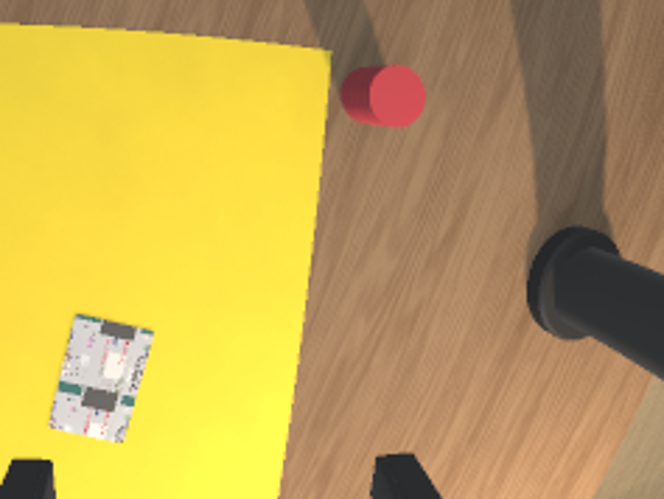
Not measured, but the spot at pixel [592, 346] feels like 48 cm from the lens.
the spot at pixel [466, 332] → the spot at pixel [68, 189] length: 31 cm.
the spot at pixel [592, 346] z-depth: 58.8 cm.
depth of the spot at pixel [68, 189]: 41.6 cm.
